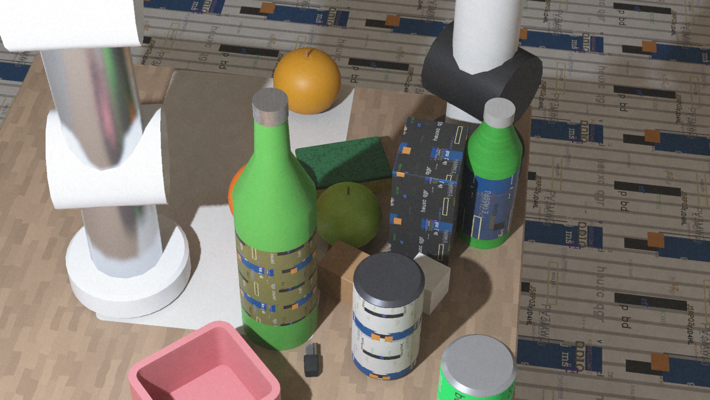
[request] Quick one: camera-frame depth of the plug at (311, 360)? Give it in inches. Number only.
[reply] 47.7
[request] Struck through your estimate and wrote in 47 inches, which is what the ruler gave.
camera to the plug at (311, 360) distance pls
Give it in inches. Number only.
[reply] 47
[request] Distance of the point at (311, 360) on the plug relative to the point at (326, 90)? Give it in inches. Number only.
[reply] 13.6
